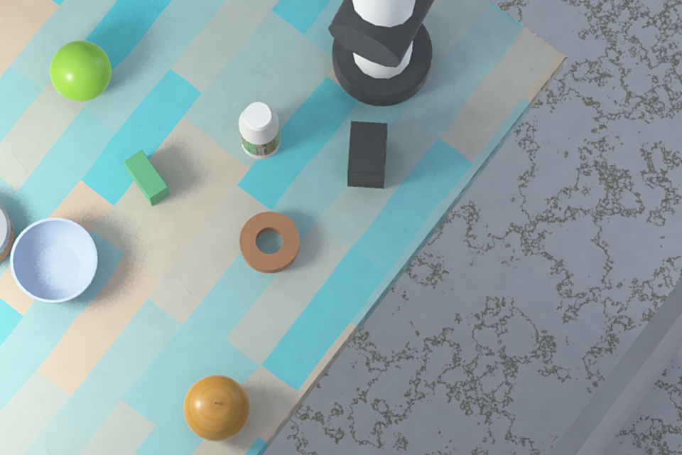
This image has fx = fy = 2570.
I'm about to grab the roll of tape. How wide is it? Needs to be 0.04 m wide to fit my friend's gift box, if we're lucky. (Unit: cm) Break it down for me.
Distance from the camera ≈ 294.2 cm
Edge pixels: (239, 242), (299, 242)
Span in the image = 299 - 239 = 60 px
True span = distance from the camera · span in the image / focal length = 294.2 · 60 / 2570 = 6.9 cm
